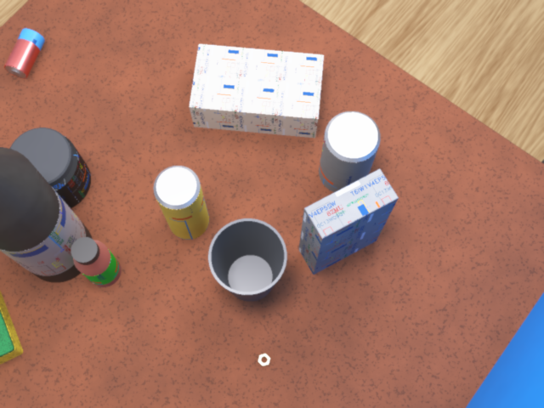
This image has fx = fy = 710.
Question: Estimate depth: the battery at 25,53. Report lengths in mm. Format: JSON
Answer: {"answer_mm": 977}

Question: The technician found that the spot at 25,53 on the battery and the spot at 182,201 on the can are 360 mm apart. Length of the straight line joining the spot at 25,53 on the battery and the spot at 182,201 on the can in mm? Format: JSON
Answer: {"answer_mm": 360}

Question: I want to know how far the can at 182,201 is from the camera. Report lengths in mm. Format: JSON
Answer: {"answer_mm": 800}

